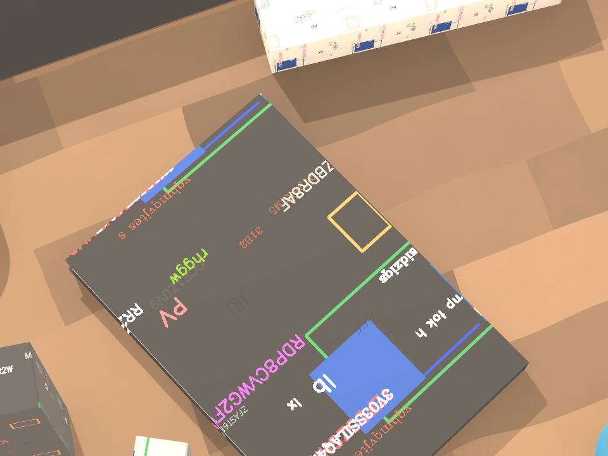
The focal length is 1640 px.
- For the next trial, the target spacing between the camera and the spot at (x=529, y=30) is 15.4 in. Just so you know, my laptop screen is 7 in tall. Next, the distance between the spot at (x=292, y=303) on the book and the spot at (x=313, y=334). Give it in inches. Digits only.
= 0.9
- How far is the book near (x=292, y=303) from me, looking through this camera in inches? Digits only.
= 39.2
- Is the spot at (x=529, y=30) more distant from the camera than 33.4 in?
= yes
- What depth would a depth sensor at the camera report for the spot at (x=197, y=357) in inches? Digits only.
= 38.7
